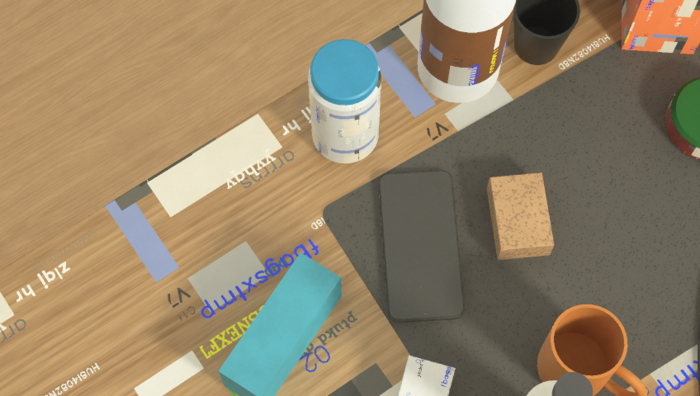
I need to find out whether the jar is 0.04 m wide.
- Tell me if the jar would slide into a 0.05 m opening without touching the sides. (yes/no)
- no
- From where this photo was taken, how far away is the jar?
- In camera coordinates, the jar has a depth of 1.2 m.
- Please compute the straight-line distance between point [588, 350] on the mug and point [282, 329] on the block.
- Taking depth into account, point [588, 350] on the mug and point [282, 329] on the block are 0.3 m apart.
